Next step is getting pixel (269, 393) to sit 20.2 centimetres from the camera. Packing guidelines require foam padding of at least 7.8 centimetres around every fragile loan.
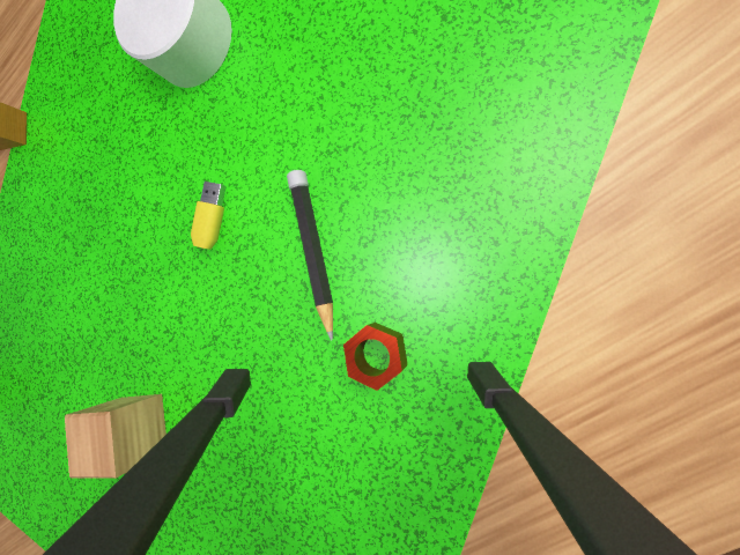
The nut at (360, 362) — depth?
16 centimetres

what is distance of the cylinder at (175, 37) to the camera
17.2 centimetres

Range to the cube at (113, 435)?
17.5 centimetres

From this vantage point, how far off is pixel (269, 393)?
18.4 centimetres

